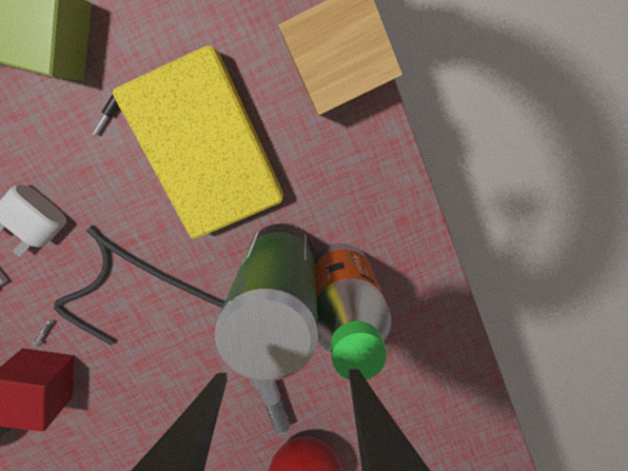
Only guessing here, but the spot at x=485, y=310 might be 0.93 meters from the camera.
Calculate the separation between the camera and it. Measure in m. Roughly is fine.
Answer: 1.18
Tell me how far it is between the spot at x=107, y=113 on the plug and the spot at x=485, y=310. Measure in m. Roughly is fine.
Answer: 1.13
